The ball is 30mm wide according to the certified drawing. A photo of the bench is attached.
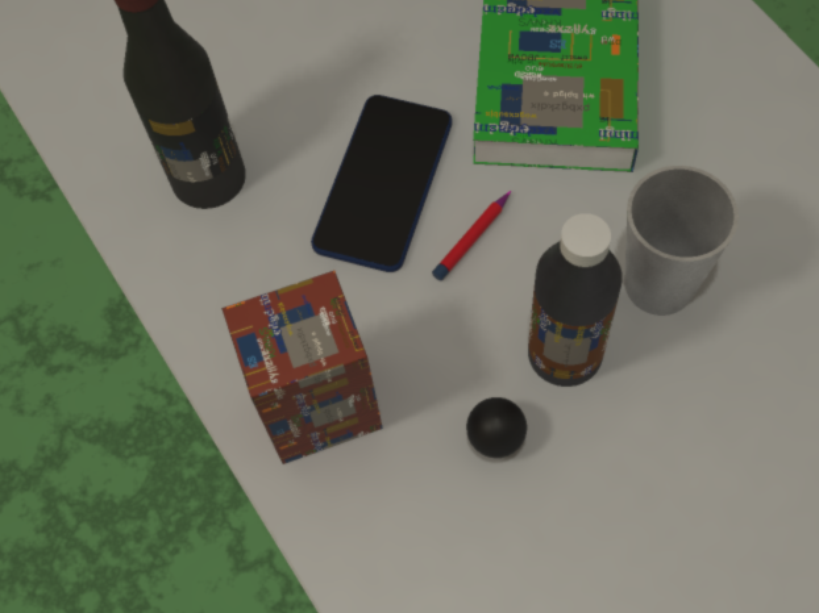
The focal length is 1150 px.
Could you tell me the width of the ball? 30mm
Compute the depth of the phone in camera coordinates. 668mm
